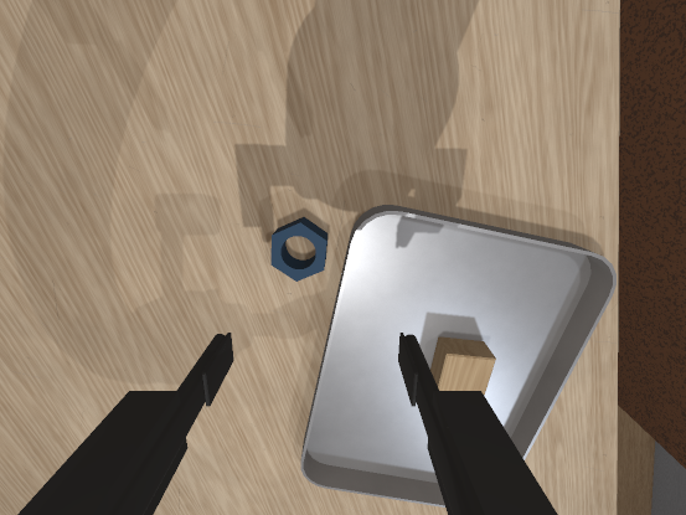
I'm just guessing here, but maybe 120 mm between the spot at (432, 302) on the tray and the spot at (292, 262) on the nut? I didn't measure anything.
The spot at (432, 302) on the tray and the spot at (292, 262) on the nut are 116 mm apart.
